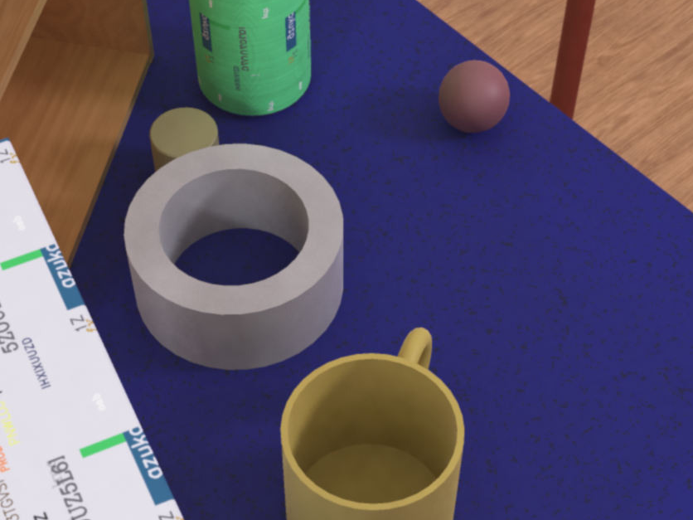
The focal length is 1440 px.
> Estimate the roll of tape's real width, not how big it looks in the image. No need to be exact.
11 cm
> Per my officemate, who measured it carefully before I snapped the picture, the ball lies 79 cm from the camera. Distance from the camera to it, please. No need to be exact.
79 cm
